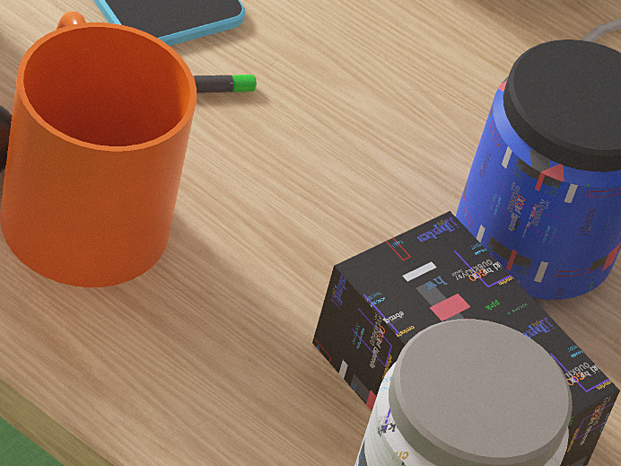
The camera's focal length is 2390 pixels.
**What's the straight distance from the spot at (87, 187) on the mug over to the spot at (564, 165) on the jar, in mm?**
224

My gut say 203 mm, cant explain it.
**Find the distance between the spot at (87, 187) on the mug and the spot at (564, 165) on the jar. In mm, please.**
224

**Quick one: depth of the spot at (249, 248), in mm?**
1184

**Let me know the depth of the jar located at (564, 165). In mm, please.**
1126

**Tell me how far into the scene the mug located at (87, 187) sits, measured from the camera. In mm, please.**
1096

